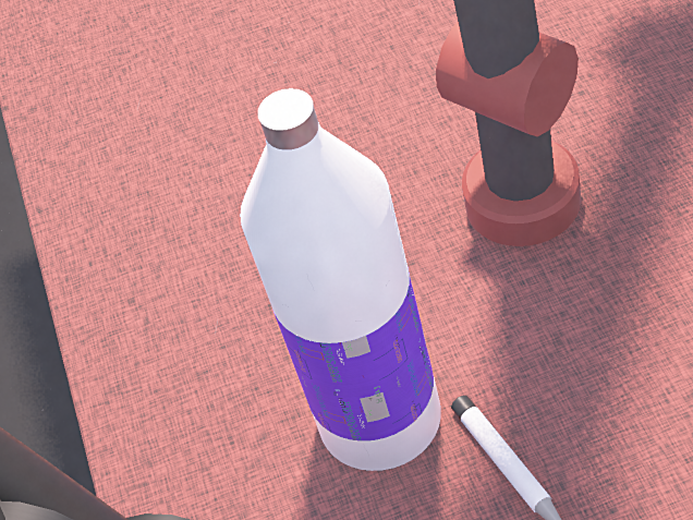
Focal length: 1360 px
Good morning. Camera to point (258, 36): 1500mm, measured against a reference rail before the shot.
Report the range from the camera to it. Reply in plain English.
Along the camera's viewing axis, point (258, 36) is 1500mm out.
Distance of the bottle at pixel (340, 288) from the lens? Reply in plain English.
The camera is separated from the bottle at pixel (340, 288) by 943mm.
